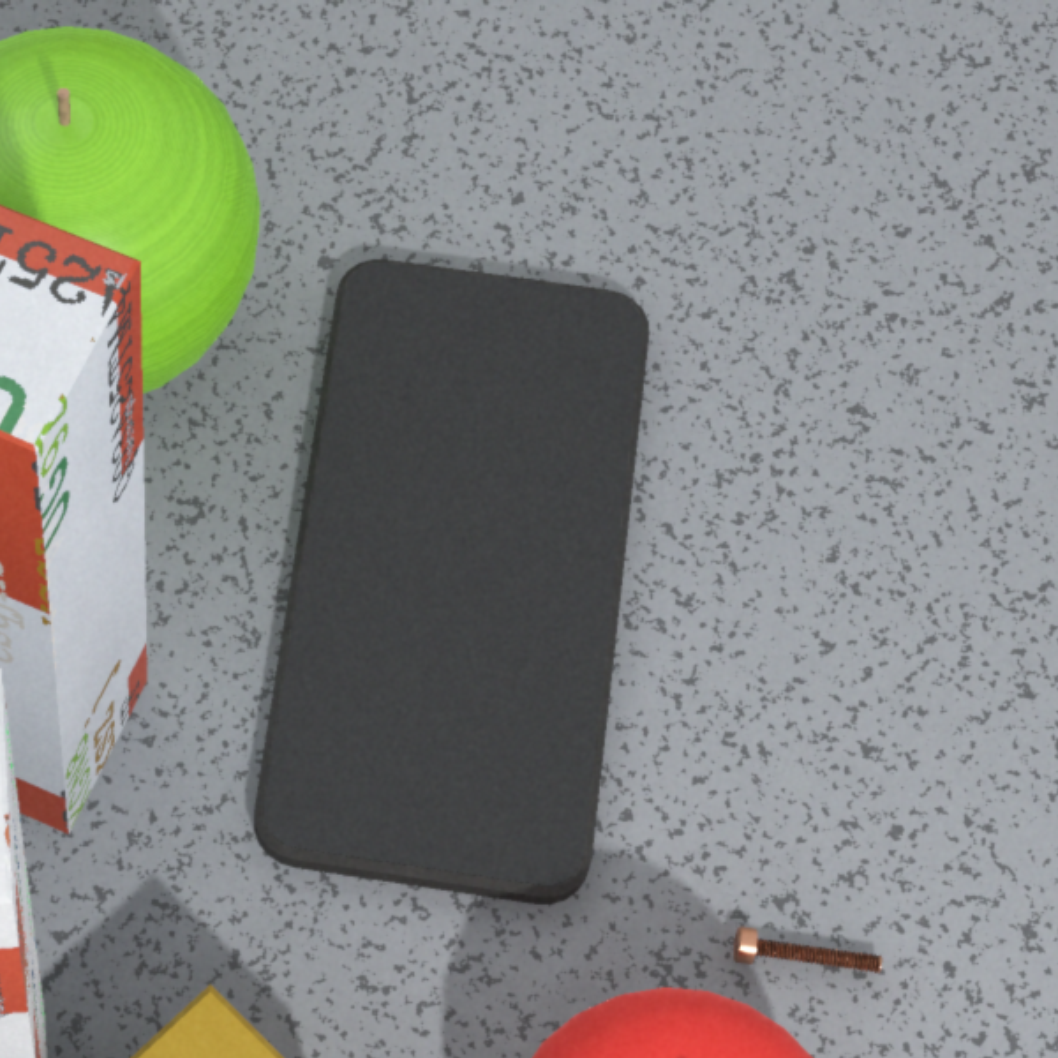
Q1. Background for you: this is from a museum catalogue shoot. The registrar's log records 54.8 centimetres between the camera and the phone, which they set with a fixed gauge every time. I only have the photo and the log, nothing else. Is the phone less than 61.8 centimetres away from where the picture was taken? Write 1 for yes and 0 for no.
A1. 1

